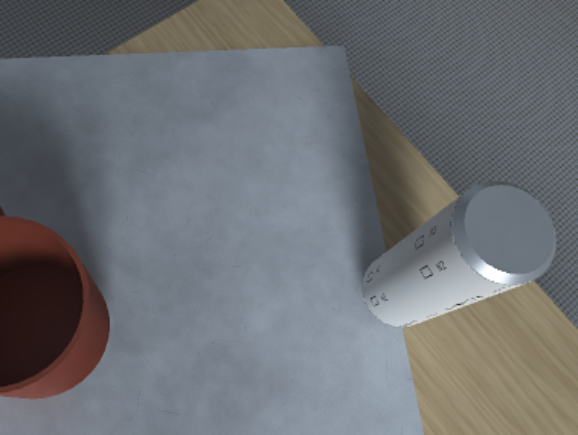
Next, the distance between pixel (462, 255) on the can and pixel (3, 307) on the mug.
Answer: roughly 277 mm
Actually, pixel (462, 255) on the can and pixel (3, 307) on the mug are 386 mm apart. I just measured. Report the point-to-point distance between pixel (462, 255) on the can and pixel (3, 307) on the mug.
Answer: 386 mm
